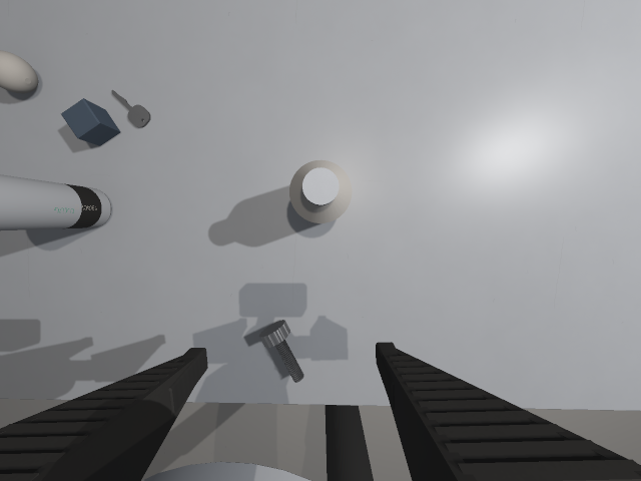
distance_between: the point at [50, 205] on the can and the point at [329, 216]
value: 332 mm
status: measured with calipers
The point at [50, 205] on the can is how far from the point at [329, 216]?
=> Measured in 3D, the distance from the point at [50, 205] on the can to the point at [329, 216] is 332 mm.
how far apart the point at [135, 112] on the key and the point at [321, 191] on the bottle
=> Measured in 3D, the distance from the point at [135, 112] on the key to the point at [321, 191] on the bottle is 342 mm.
